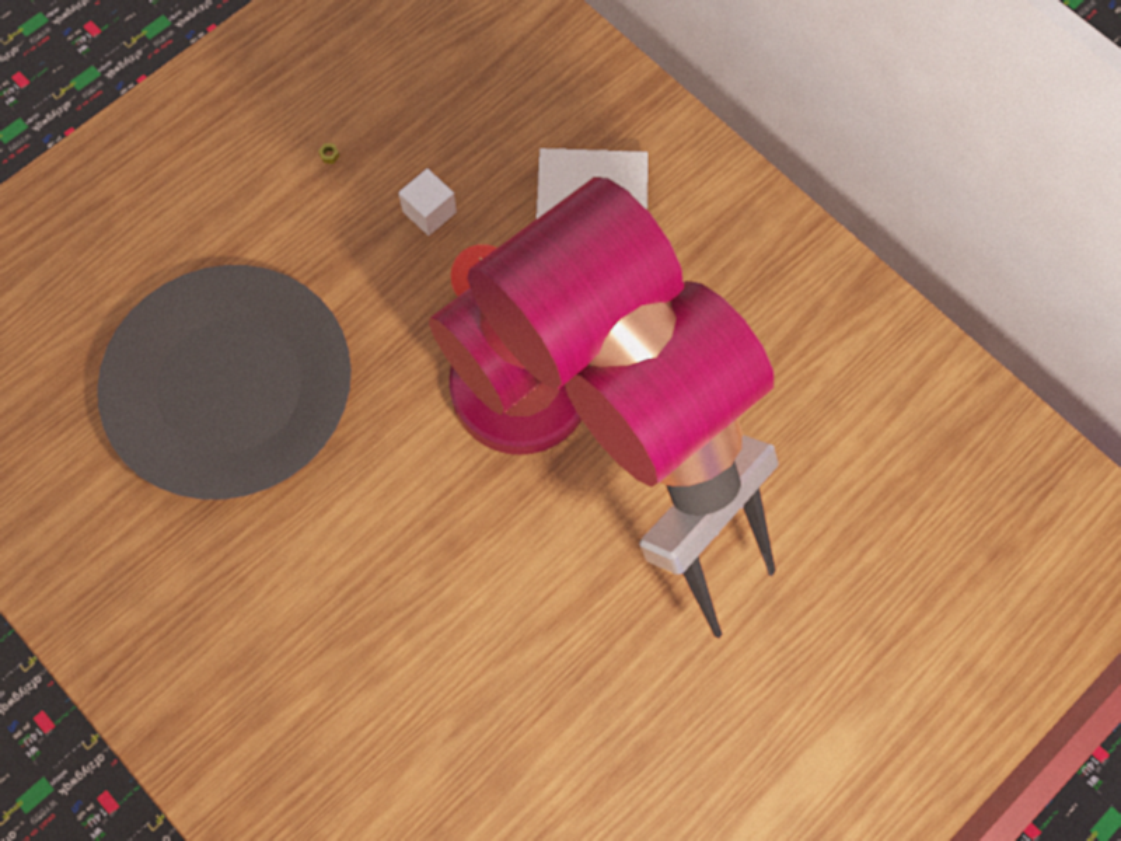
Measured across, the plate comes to 0.26 meters.
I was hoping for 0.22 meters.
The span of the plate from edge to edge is 0.26 meters.
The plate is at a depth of 1.35 meters.
